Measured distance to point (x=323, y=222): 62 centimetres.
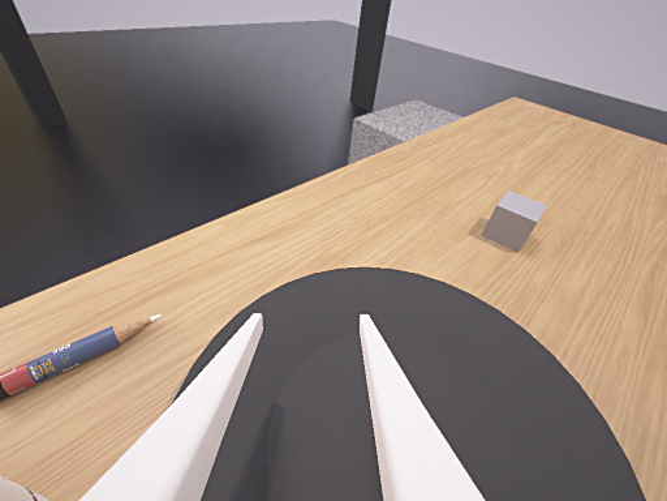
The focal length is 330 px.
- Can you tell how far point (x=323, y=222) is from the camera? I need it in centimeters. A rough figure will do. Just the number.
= 62
